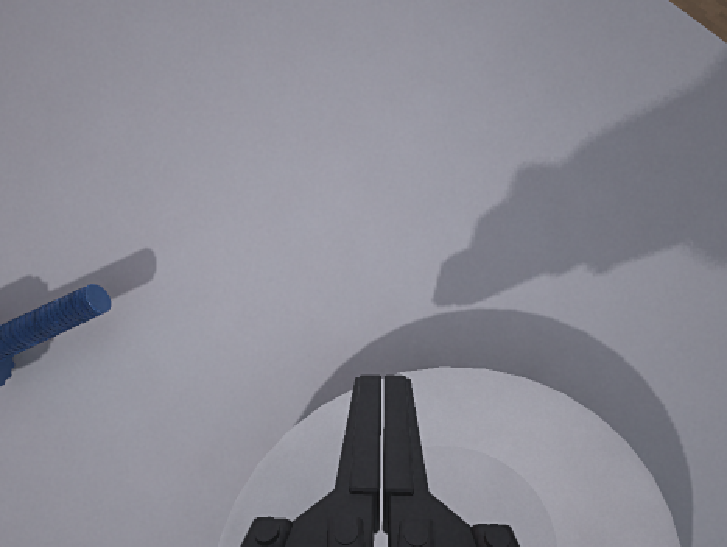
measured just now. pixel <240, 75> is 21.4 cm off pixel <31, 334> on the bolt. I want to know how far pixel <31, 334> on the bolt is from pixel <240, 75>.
21.4 cm
